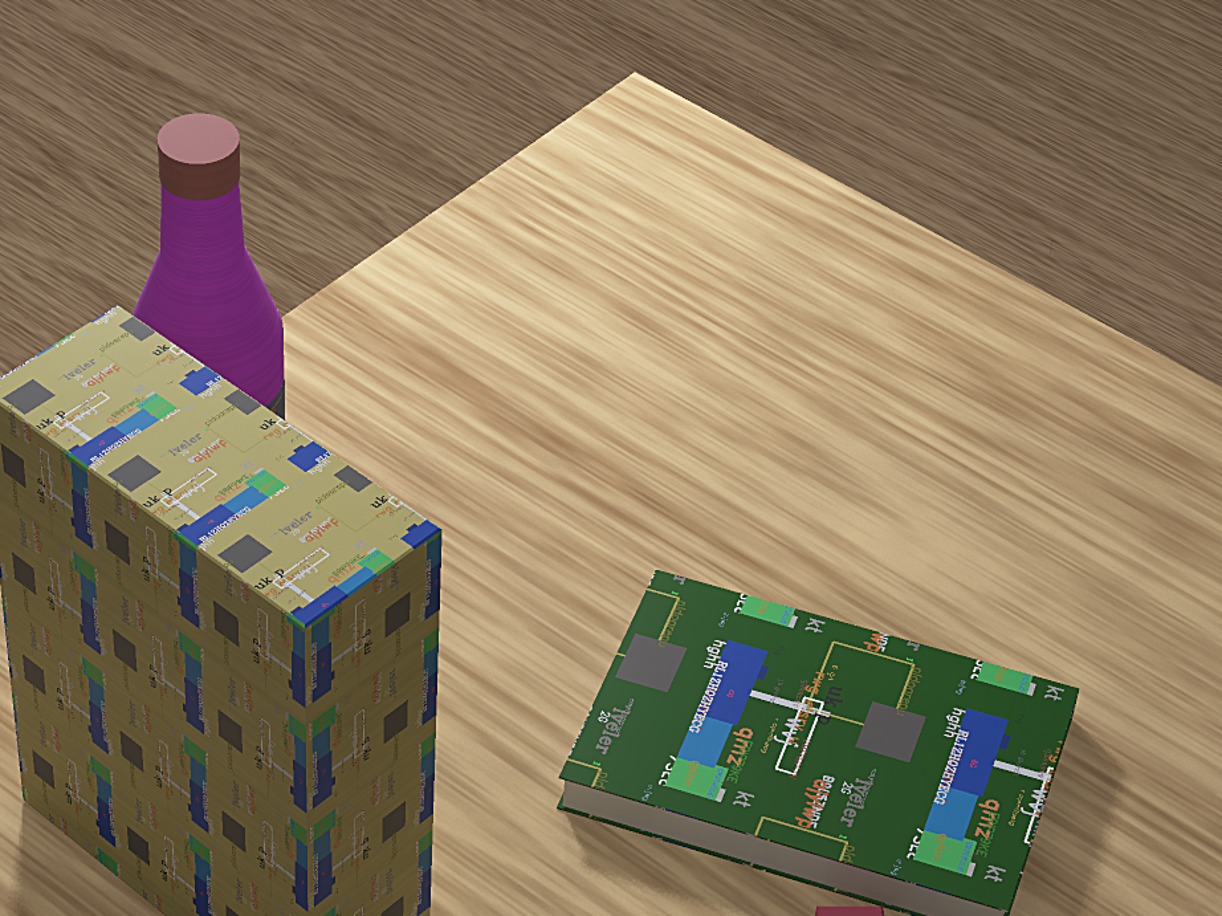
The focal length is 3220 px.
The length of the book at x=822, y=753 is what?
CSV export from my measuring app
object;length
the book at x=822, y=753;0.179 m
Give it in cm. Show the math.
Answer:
True size = 17.9 cm, as given
There's nothing to calculate: the length is 17.9 cm.
